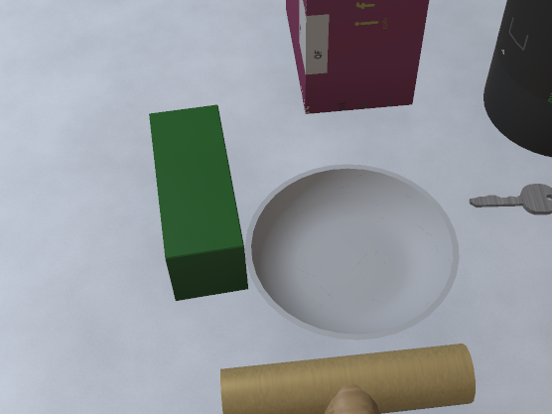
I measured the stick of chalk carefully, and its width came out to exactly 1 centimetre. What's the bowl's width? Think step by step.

Distance ≈ 38.3 cm
Opposite edges: (245, 251), (458, 251)
Size in pixels = 458 − 245 = 213 px
Focal length ≈ 780 px
Real size = distance × size in pixels ÷ focal length = 38.3 × 213 ÷ 780 = 10.5 cm
